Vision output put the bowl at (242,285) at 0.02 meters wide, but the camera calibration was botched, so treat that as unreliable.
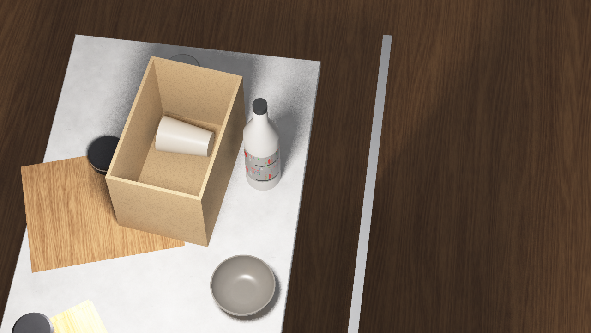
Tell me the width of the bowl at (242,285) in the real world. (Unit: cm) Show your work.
Distance ≈ 263.8 cm
Opposite edges: (210, 285), (274, 285)
Span in pixels = 274 - 210 = 64 px
Focal length ≈ 1270 px
Real span = distance * span in pixels / focal length = 263.8 * 64 / 1270 = 13.3 cm
